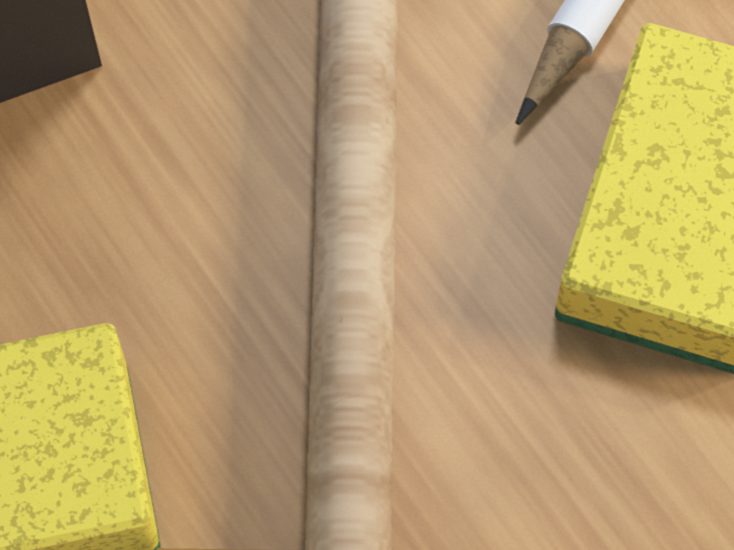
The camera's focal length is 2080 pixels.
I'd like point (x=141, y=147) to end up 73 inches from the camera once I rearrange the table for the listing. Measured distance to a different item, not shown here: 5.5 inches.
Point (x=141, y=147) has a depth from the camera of 26.5 inches.
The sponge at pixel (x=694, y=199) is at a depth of 24.8 inches.
